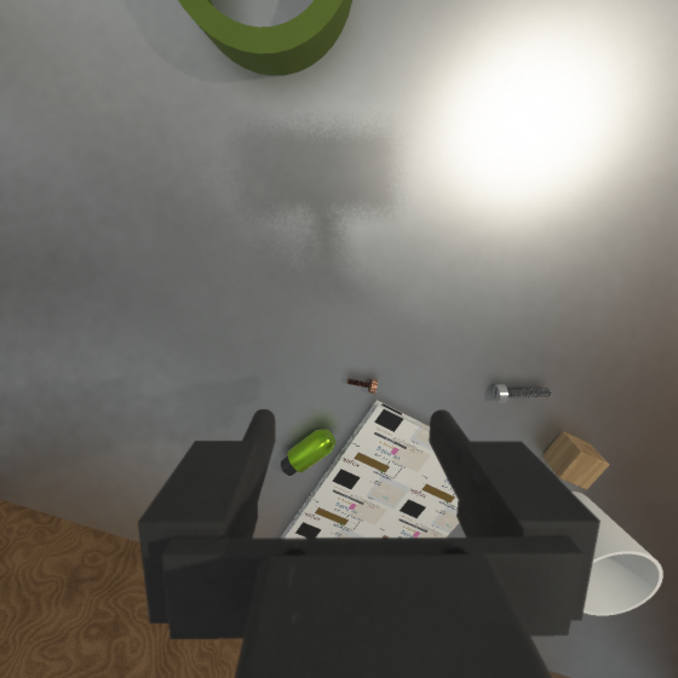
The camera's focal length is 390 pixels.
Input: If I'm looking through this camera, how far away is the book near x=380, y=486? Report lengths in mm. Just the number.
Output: 364
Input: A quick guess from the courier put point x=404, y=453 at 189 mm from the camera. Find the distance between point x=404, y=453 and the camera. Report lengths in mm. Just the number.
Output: 350
